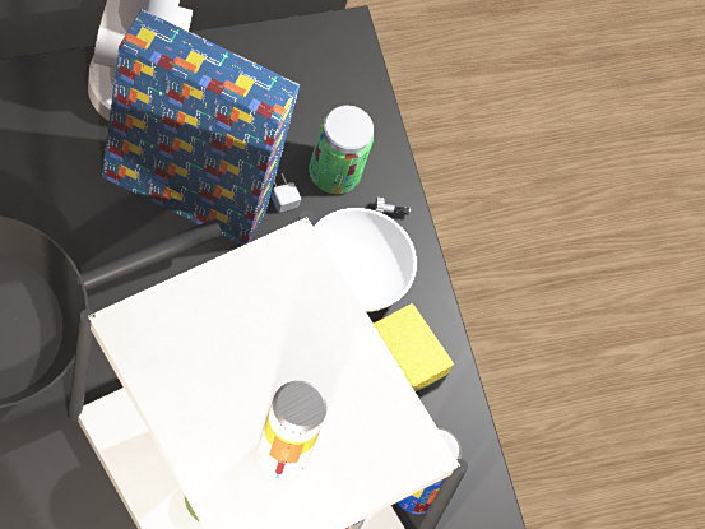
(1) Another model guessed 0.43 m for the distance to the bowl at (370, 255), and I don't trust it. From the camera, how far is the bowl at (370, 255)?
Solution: 2.79 m
